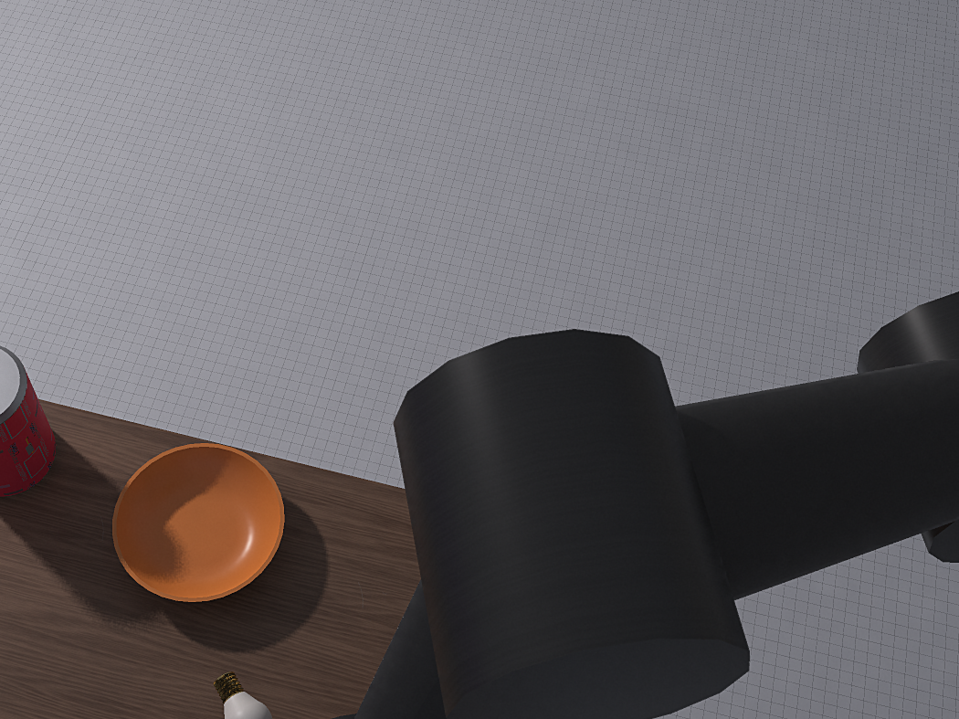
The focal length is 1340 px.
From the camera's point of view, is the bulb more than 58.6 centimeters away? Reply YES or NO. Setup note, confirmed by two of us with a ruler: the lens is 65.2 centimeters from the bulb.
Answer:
YES
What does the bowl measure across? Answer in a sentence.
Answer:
The width across the bowl works out to 9 centimeters.
